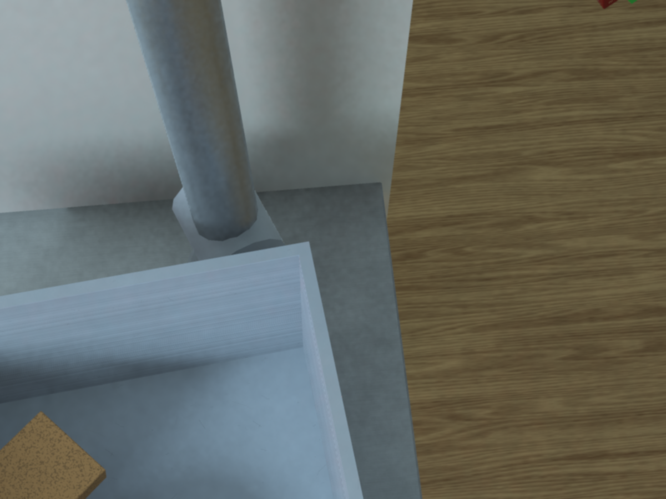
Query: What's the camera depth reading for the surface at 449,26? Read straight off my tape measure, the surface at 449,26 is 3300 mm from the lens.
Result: It's 3300 mm away.
